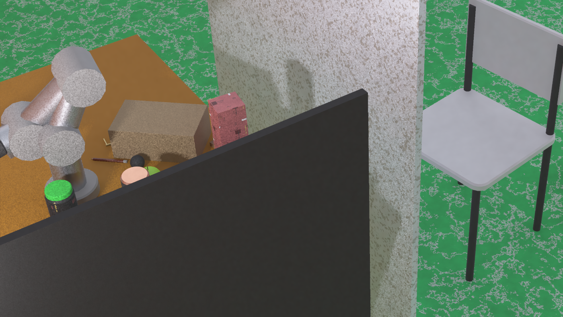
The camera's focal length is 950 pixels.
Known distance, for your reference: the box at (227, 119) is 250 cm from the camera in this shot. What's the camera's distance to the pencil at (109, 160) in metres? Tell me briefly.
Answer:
The distance from the camera to the pencil at (109, 160) is 2.65 m.
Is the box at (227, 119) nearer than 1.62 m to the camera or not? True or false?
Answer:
false
